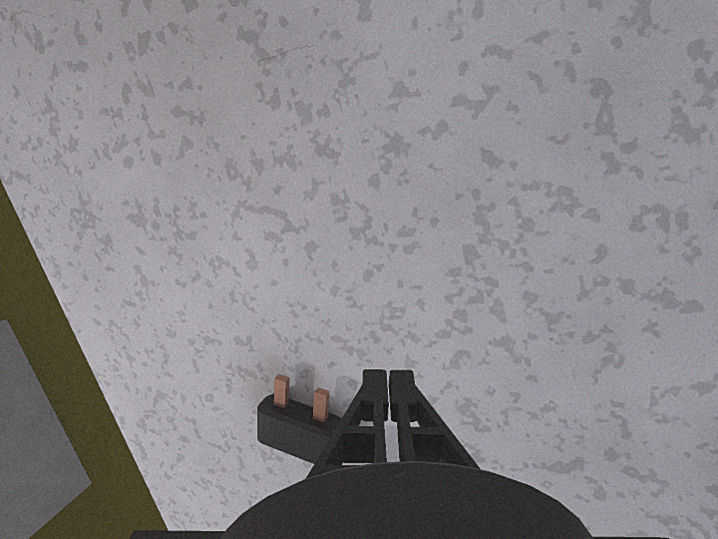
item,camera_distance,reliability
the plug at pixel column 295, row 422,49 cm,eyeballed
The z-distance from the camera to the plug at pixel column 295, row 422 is 23.2 cm.
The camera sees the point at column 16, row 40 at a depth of 23 cm.
